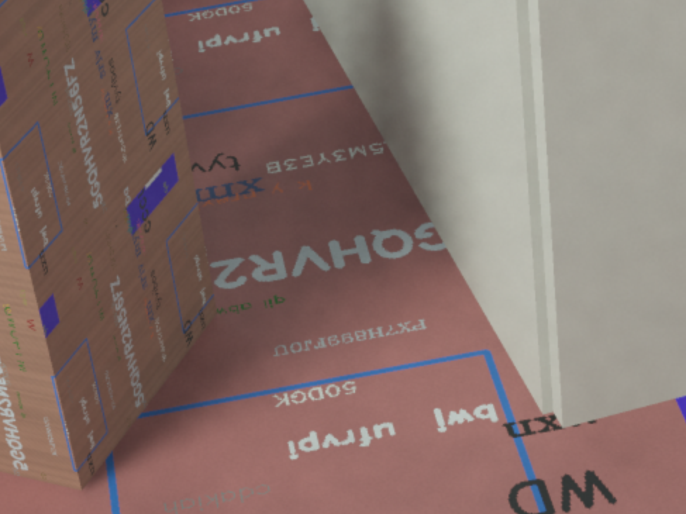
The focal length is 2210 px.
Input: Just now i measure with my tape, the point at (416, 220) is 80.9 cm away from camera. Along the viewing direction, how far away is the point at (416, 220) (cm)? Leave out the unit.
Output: 80.9
